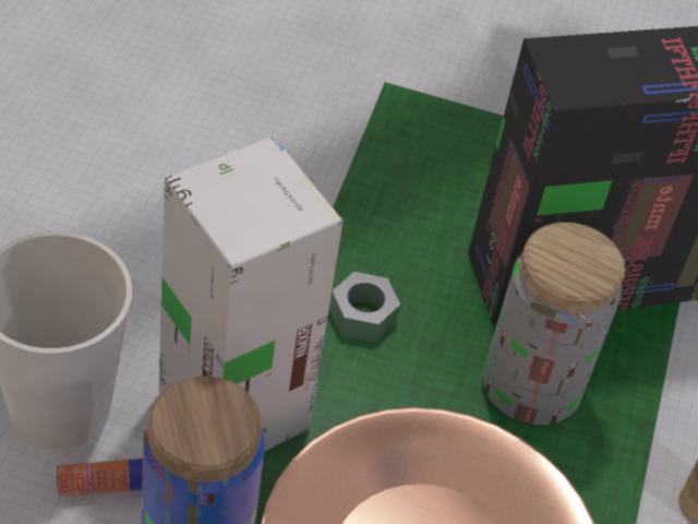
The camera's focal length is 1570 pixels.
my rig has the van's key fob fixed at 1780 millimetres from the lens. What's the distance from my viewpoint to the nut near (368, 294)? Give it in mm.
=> 1028
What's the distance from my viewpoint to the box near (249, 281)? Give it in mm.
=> 806
